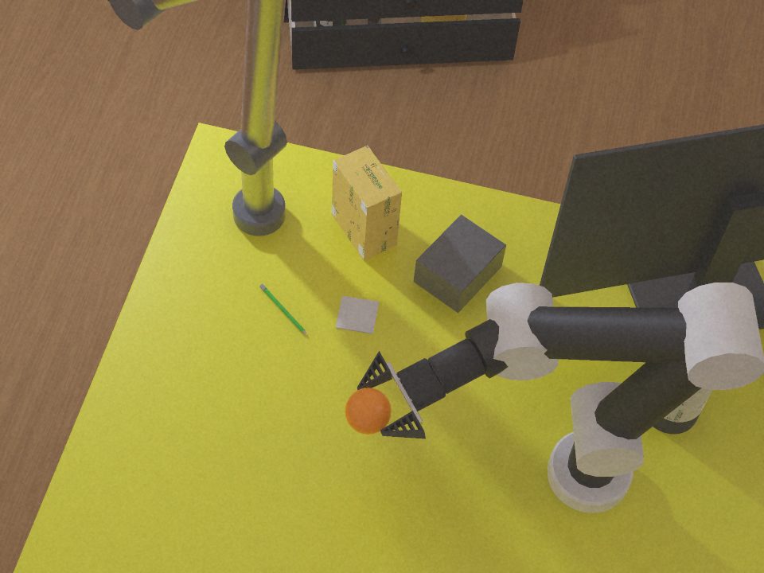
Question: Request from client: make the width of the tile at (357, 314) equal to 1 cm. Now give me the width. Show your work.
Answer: Depth ≈ 221.8 cm
Opposite edges: (339, 311), (376, 318)
Span in pixels = √((376 − 339)² + (318 − 311)²) = 38 px
Focal length ≈ 1400 px
Actual span = depth × span in pixels / focal length = 221.8 × 38 / 1400 = 6.0 cm
